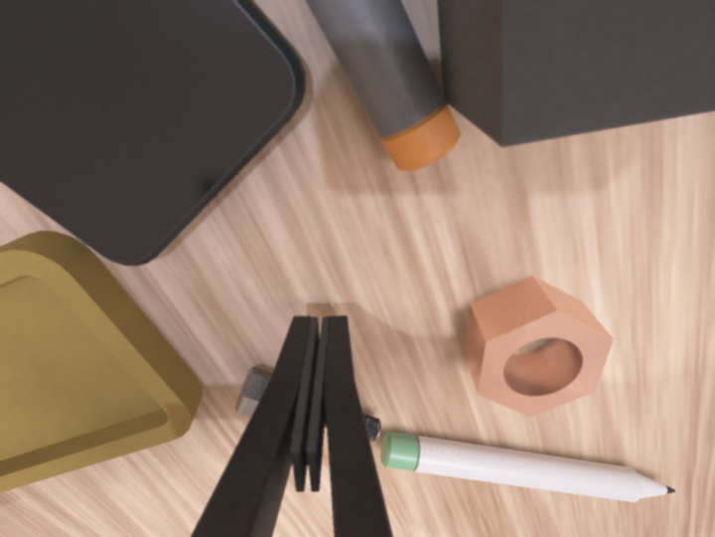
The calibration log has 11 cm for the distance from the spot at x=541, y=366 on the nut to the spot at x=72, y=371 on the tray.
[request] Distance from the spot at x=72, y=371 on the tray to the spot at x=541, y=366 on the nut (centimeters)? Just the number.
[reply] 11
